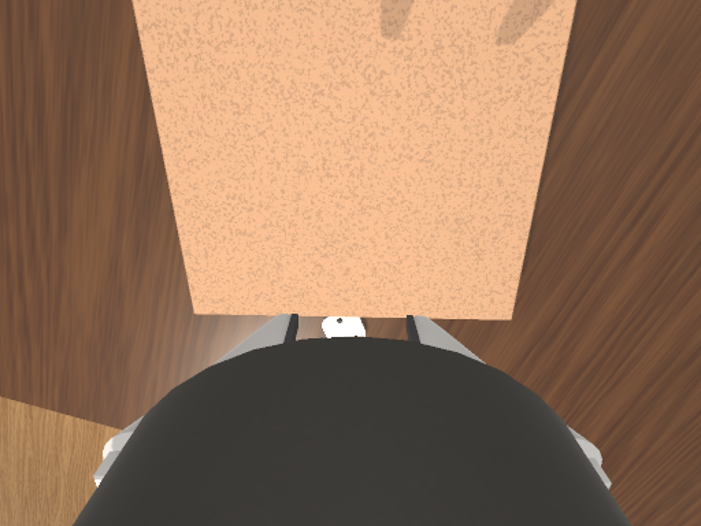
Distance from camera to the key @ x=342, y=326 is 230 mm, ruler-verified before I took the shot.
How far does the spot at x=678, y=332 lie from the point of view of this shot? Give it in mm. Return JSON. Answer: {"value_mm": 227}
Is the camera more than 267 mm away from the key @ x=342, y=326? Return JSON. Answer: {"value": false}
